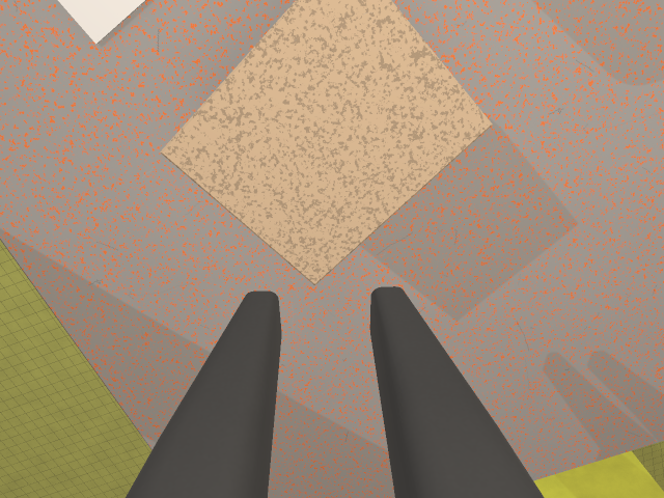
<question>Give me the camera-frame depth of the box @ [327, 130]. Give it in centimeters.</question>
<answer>17.6 cm</answer>
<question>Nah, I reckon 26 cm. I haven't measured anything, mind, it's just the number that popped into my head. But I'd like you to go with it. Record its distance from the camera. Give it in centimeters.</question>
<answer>17.6 cm</answer>
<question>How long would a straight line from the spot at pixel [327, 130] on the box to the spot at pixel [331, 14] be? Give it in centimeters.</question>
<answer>3.7 cm</answer>
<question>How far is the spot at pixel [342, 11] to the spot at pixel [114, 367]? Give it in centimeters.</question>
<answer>27.4 cm</answer>
